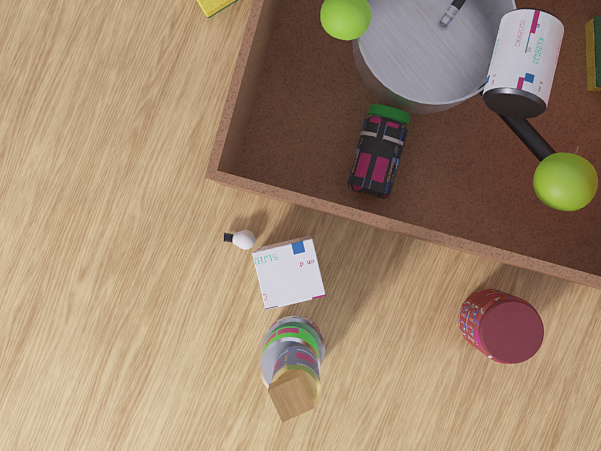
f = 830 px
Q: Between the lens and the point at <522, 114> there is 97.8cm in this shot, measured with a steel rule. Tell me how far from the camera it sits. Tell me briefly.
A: It's 97.8cm away.
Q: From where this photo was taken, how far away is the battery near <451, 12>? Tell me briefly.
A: The depth is 111.8cm.
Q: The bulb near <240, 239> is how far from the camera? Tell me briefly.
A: That's 111.6cm.
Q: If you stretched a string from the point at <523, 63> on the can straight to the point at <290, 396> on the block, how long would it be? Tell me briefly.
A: Straight line: 45.2cm.
